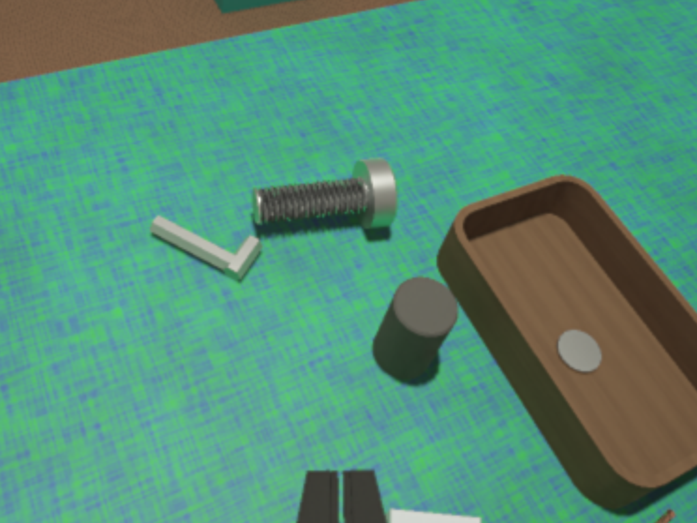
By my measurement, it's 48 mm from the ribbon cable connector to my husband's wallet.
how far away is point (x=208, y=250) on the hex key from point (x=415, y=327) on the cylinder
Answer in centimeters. around 9.3 centimeters
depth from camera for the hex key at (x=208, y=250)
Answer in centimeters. around 29.6 centimeters
